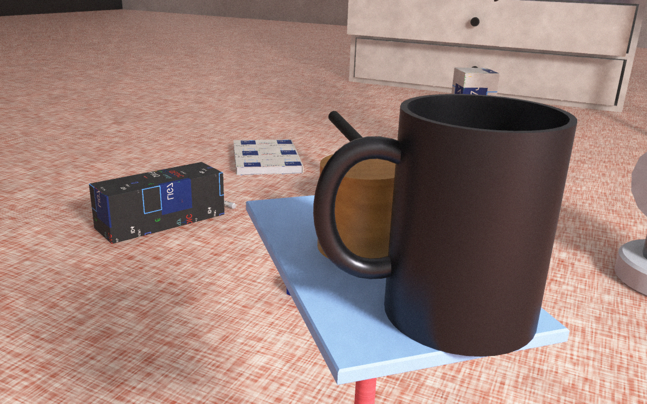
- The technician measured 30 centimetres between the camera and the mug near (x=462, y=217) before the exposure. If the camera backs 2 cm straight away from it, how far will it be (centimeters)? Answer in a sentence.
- That comes to 32 cm.
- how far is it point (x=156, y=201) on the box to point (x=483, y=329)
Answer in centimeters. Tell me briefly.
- Straight line: 89.8 cm.
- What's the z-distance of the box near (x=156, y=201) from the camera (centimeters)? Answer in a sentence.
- The camera is 111.8 cm from the box near (x=156, y=201).
